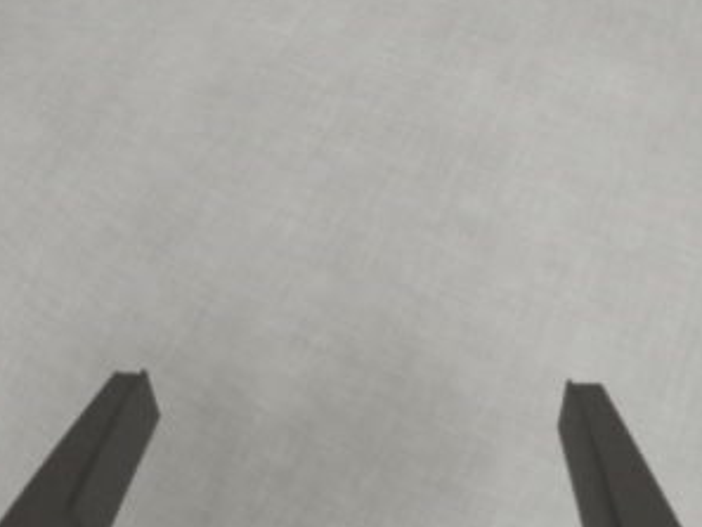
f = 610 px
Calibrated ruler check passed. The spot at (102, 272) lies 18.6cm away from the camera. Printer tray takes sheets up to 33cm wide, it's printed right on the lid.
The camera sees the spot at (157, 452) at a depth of 16.4cm.
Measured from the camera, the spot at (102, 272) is 18.6cm away.
